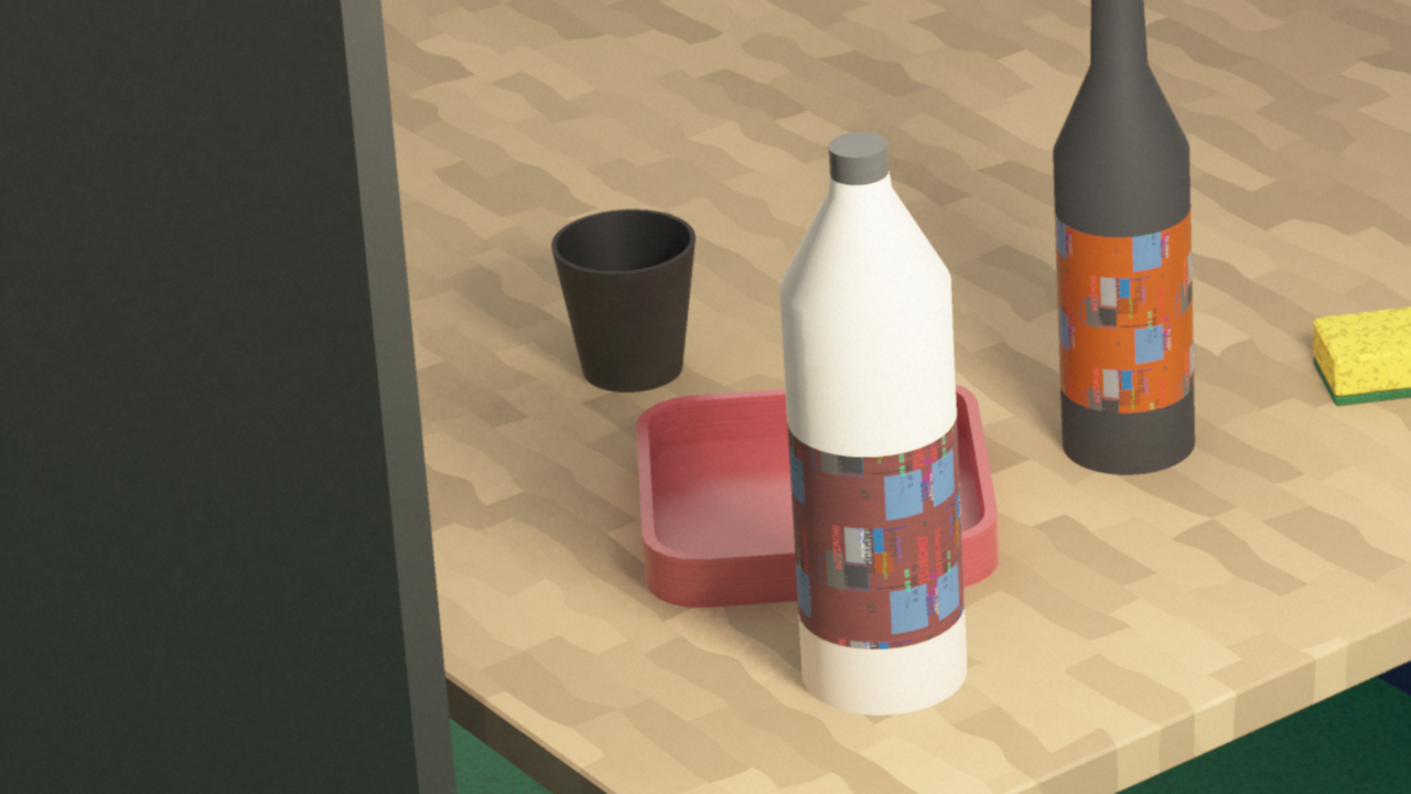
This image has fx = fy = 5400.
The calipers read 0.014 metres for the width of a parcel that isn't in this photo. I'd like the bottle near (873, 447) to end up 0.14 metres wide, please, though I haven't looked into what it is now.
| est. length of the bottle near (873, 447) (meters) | 0.32 |
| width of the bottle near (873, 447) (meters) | 0.09 |
